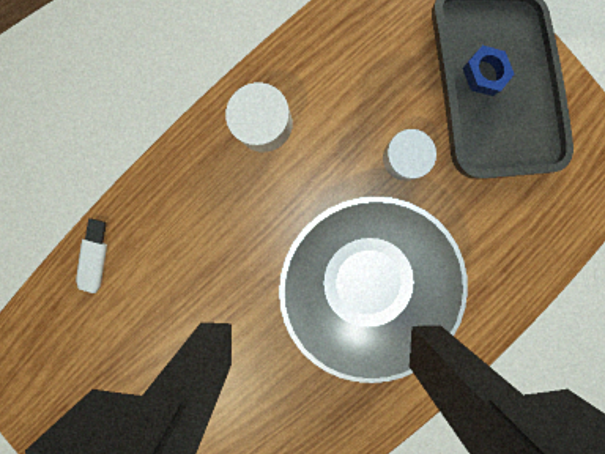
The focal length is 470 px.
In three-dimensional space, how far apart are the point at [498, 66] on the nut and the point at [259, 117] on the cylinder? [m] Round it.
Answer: 0.18 metres.
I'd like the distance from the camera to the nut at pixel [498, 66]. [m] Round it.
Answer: 0.32 metres.
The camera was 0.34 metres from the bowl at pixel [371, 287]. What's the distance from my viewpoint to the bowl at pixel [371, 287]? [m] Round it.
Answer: 0.34 metres.
